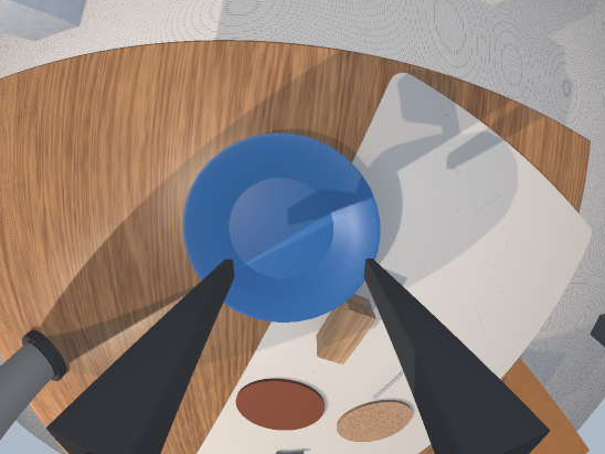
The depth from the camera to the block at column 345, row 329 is 20.4 cm.
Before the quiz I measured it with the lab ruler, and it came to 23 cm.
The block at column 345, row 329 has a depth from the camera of 23 cm.
